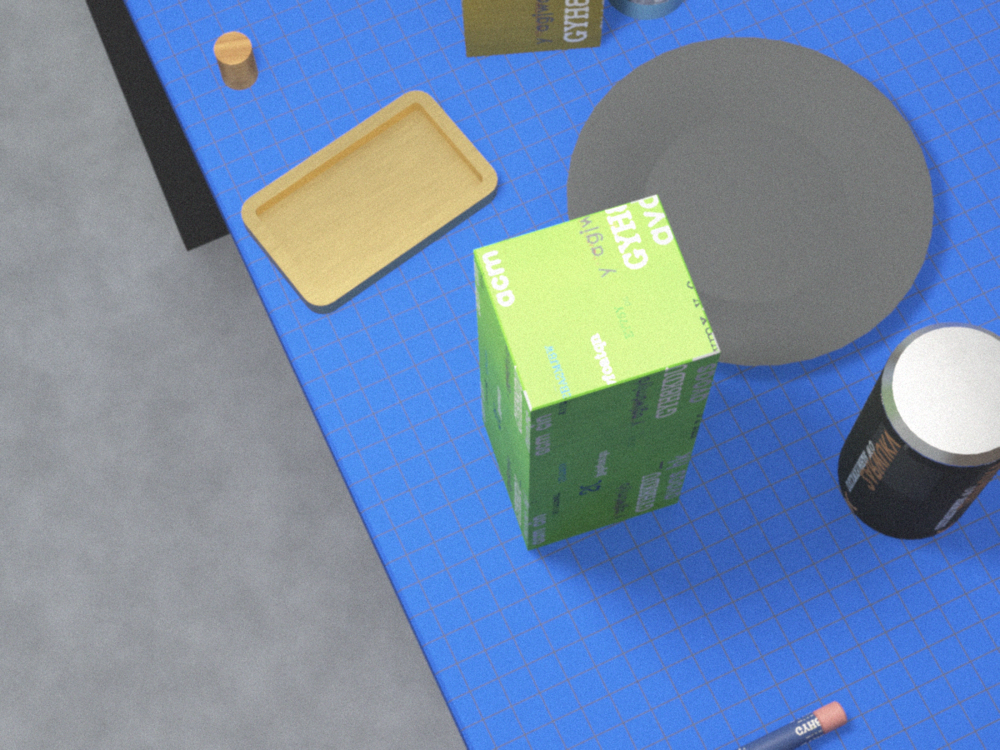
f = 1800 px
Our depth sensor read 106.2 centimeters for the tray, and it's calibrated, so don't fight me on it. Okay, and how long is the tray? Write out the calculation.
Distance ≈ 106.2 cm (given)
Opposite edges: (274, 266), (463, 135)
Apparent span = sqrt((463 - 274)^2 + (266 - 135)^2) = 230 px
Actual span = distance * apparent span / focal length = 106.2 * 230 / 1800 = 13.6 cm
